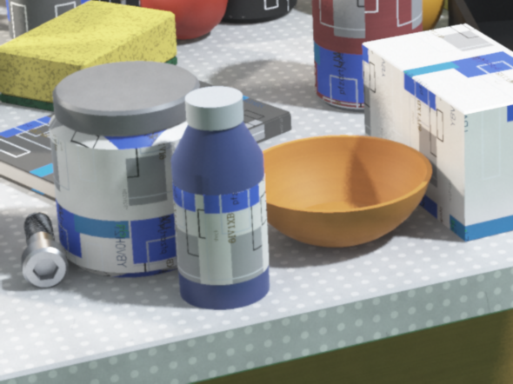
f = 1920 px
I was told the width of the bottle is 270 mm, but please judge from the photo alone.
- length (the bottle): 120 mm
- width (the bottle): 48 mm
